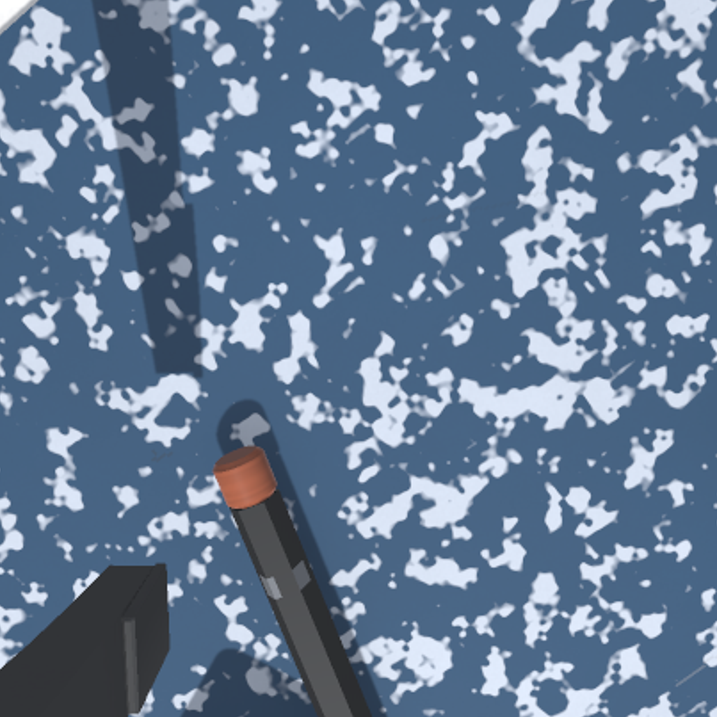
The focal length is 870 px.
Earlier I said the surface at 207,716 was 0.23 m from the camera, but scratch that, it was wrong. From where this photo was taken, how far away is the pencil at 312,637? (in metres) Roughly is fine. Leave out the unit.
0.16
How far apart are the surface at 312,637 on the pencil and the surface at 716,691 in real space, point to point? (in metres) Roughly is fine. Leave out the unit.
0.08
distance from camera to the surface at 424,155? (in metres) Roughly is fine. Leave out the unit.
0.16
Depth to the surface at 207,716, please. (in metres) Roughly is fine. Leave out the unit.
0.18
